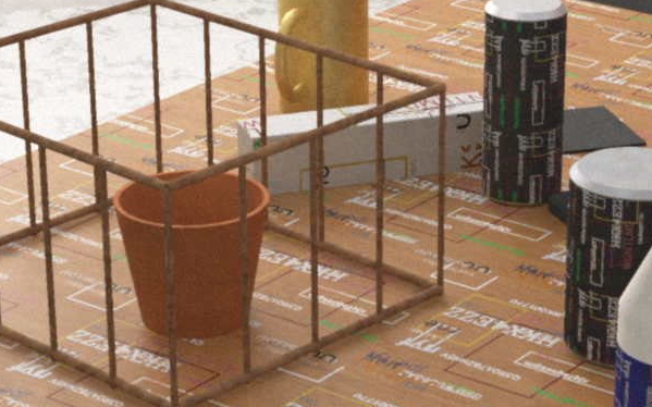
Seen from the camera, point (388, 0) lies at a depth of 4.14 m.
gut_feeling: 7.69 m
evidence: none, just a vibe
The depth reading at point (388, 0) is 4.14 m.
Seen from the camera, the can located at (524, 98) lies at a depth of 1.48 m.
